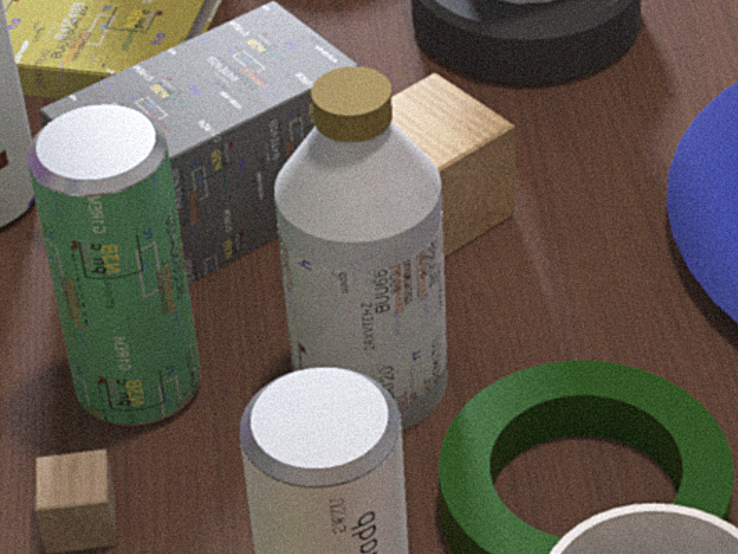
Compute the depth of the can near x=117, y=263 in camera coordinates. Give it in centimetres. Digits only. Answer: 78.4
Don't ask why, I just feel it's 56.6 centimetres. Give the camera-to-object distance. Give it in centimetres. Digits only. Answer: 78.4
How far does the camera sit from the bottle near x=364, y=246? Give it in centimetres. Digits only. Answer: 76.7
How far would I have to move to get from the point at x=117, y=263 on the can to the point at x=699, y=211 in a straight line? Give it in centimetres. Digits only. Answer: 28
